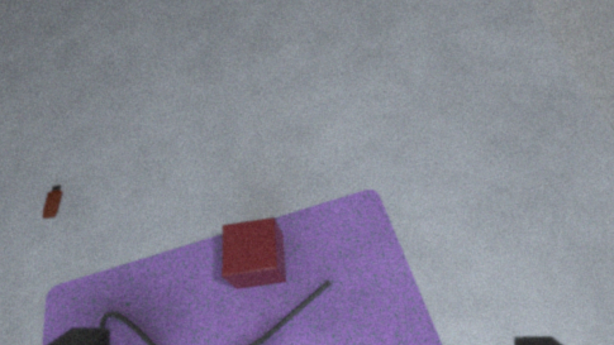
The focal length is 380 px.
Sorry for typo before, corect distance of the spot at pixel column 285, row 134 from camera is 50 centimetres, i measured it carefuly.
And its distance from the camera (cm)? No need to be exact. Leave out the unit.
50
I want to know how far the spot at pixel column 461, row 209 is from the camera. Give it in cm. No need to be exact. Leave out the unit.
42
